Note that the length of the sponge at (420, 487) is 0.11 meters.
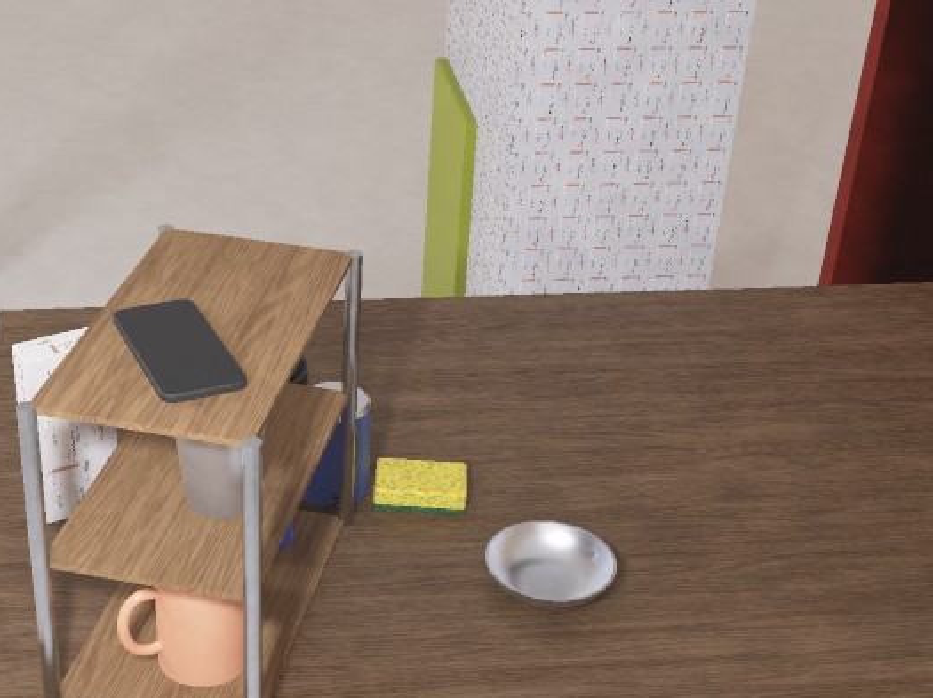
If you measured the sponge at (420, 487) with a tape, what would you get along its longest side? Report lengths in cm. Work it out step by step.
Actual size ~ 11.0 cm (as stated)
There's nothing to calculate: the length is 11.0 cm.
